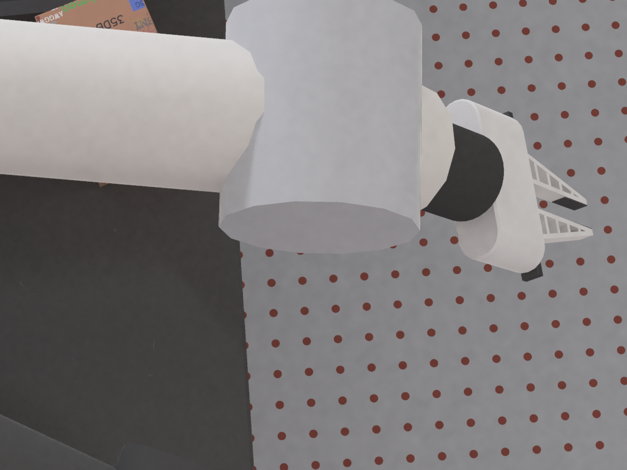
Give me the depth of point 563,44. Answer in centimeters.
256cm.
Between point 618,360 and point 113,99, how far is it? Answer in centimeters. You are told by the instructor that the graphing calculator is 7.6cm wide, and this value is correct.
142.4cm.
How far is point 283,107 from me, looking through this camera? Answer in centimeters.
113.1cm.
